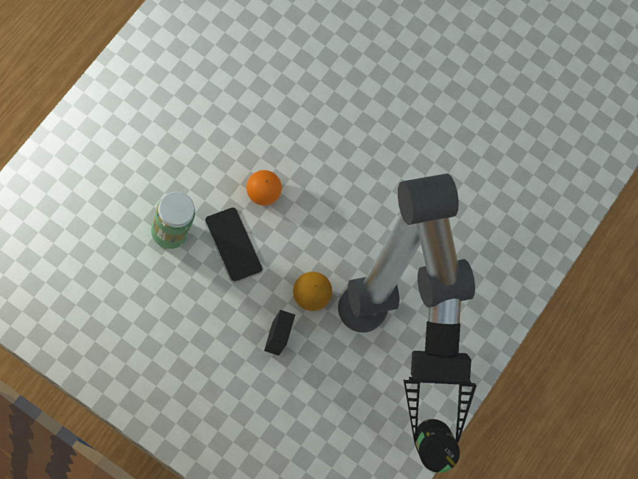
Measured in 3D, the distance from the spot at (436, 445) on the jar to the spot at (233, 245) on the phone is 0.65 m.
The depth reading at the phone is 3.06 m.
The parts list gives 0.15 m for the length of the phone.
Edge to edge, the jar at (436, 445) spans 0.07 m.
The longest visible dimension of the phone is 0.15 m.
